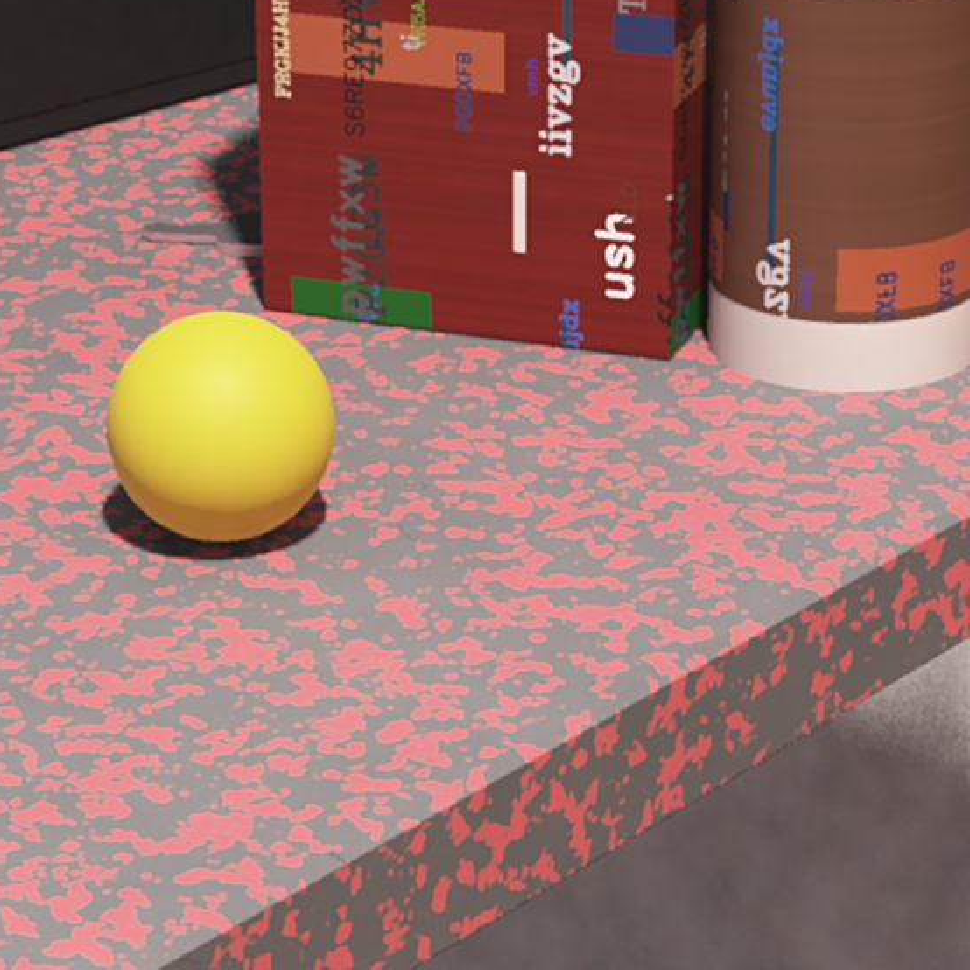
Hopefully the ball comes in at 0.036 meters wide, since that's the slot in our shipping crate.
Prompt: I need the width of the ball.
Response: About 0.042 meters.

